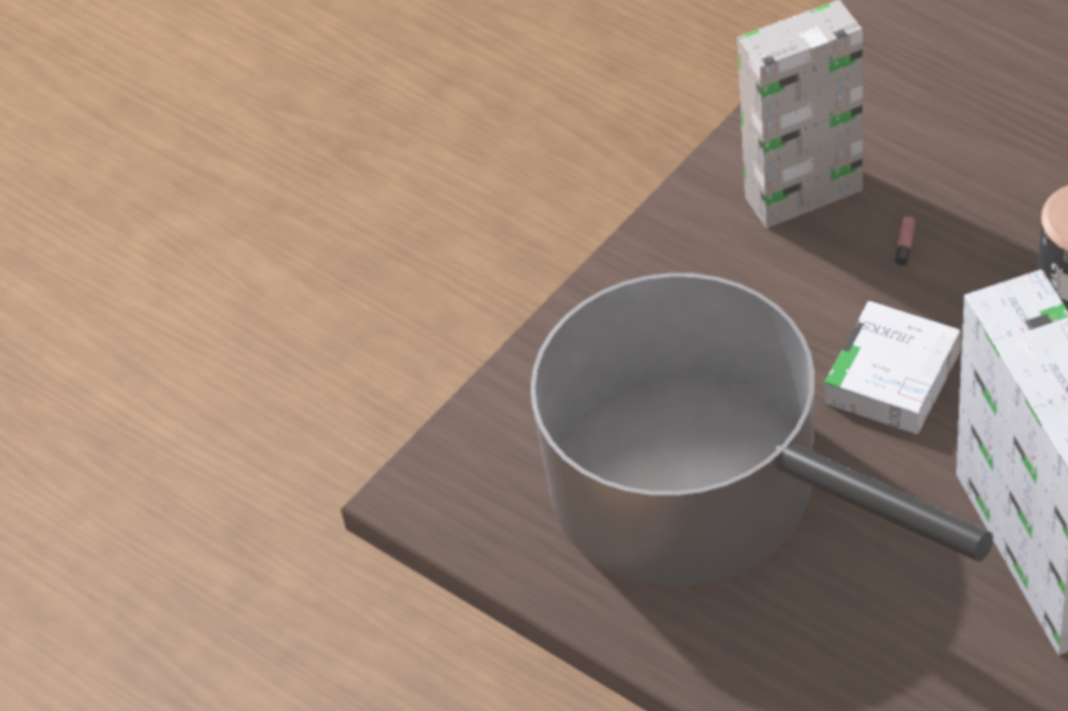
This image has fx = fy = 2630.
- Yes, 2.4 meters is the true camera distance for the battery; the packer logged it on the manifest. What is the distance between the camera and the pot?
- 2.27 meters
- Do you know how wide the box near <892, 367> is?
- 0.09 meters
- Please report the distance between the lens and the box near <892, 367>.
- 2.28 meters
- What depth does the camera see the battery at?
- 2.4 meters
